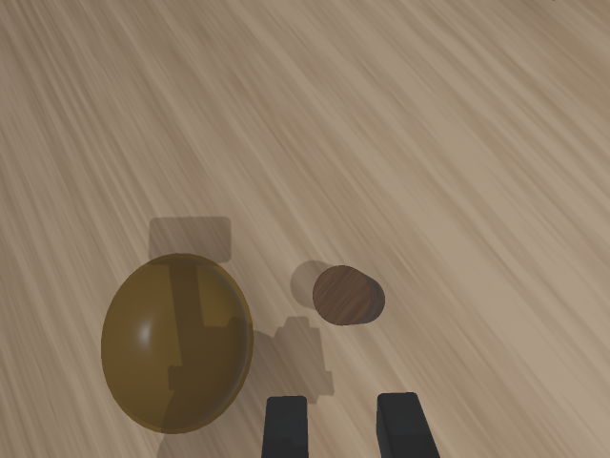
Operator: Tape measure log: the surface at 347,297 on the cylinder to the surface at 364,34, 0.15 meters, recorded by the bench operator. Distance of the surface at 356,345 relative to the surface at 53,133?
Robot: I get 0.242 meters.
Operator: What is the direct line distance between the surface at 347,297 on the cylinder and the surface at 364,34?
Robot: I get 0.15 meters.
